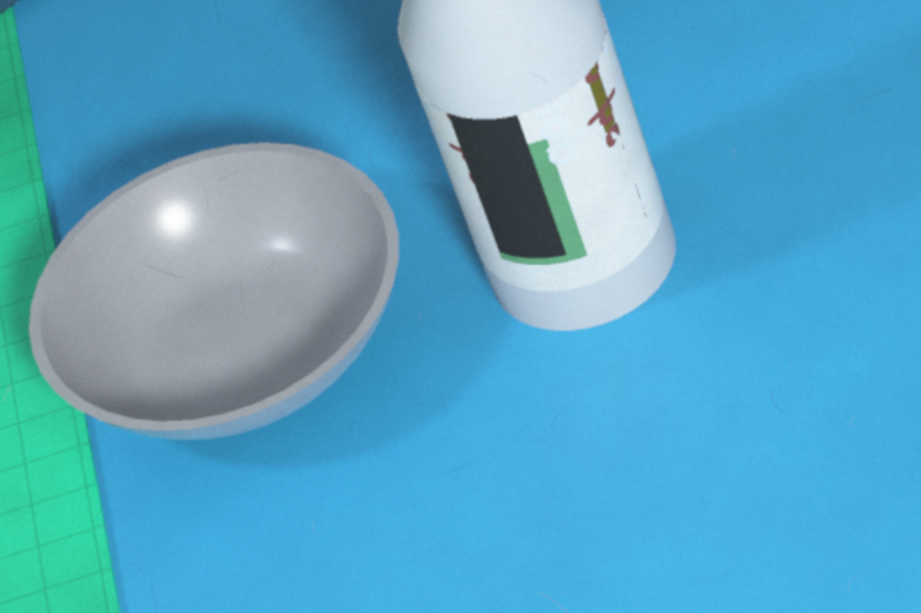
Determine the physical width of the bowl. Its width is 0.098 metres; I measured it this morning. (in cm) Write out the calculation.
True size: about 9.8 cm (your figure)
There's nothing to calculate: the width is 9.8 cm.
